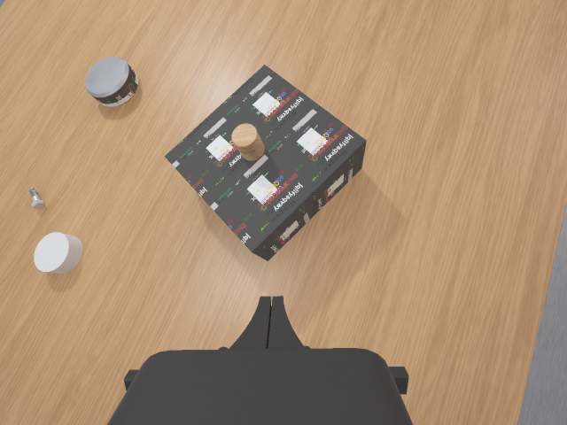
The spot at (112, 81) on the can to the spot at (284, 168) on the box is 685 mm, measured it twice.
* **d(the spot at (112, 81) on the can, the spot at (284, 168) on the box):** 685 mm
